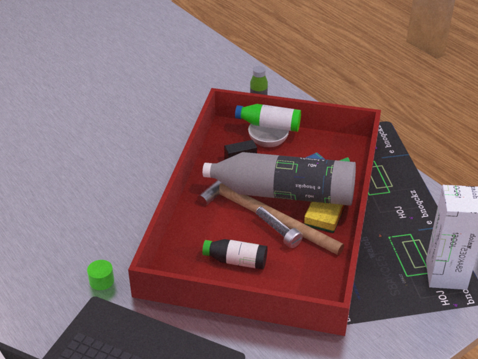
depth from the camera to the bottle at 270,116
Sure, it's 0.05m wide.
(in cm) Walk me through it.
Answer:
Physical span = 5.0 cm (given)
Edge pixels: (266, 127), (269, 105)
Span in pixels = sqrt((269 - 266)^2 + (127 - 105)^2) = 22 px
Focal length ≈ 790 px
Distance from the camera = focal length * physical span / span in pixels = 790 * 5.0 / 22 = 179.5 cm
